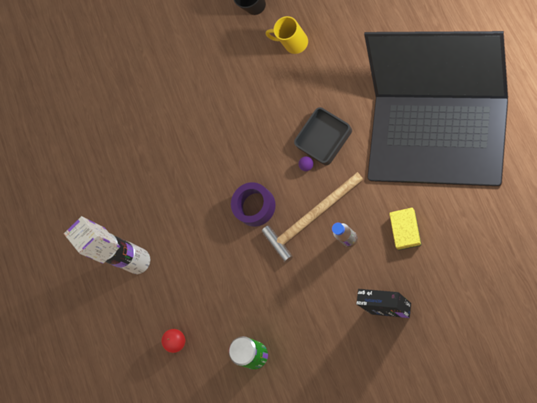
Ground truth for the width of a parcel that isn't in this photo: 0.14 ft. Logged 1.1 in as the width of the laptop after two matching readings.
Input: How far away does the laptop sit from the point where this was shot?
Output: 9.2 ft.
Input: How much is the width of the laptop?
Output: I think there's been a mix-up: it looks like 1.1 ft, not 1.1 in.
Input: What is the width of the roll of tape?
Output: 0.4 ft.
